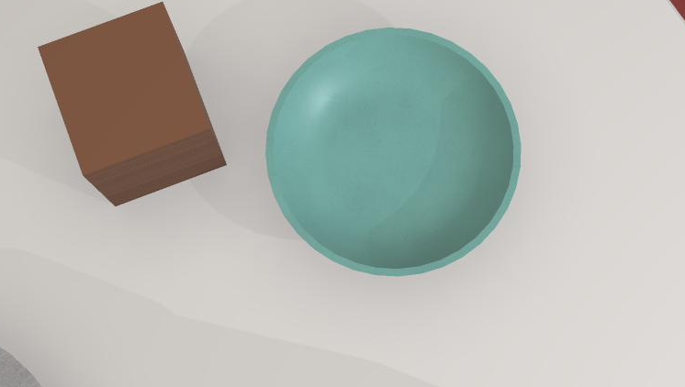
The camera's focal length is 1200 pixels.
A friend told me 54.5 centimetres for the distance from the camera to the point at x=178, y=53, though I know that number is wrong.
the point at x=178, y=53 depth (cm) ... 44.1
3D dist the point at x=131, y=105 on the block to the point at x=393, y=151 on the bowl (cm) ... 11.4
